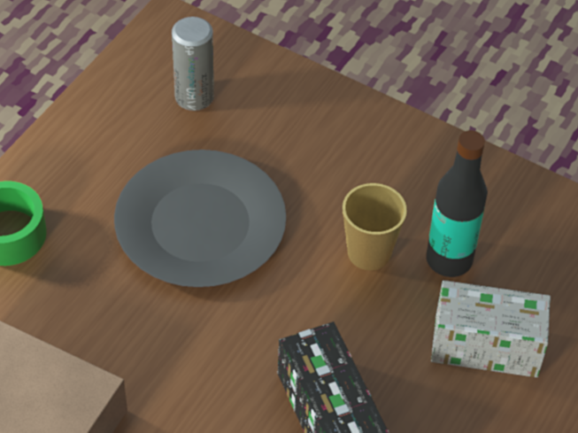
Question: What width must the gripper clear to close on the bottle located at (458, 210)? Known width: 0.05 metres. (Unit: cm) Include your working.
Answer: Real span ≈ 5.0 cm (your figure)
There's nothing to calculate: the width is 5.0 cm.
